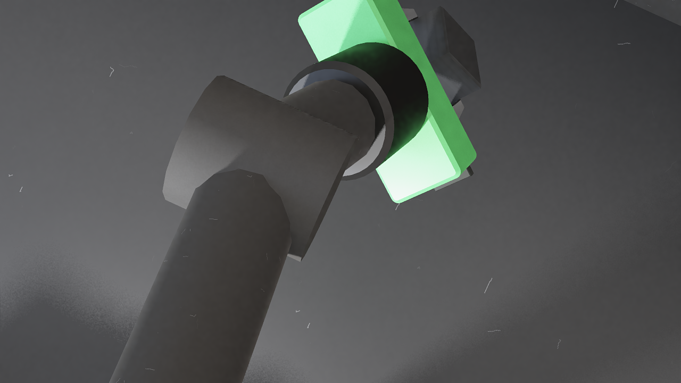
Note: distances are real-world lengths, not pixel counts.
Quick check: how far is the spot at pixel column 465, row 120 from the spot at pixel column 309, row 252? Around 174 mm
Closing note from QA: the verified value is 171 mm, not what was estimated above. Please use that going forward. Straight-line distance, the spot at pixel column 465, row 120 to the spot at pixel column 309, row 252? 171 mm
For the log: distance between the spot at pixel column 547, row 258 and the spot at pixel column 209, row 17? Around 348 mm
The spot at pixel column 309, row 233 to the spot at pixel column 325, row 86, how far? Around 87 mm
